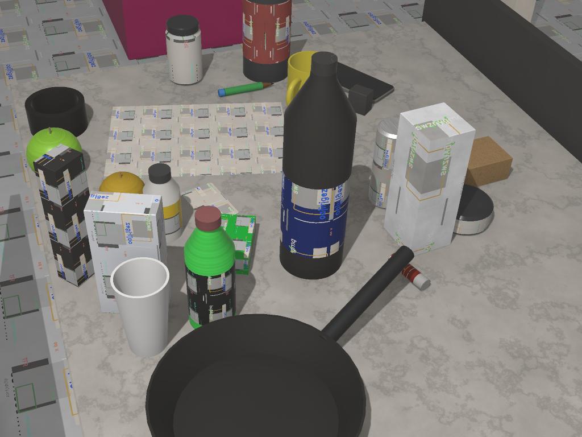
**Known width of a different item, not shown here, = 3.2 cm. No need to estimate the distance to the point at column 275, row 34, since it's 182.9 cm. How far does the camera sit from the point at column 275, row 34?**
182.9 cm.

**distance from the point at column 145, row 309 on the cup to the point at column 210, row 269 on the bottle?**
11.4 cm.

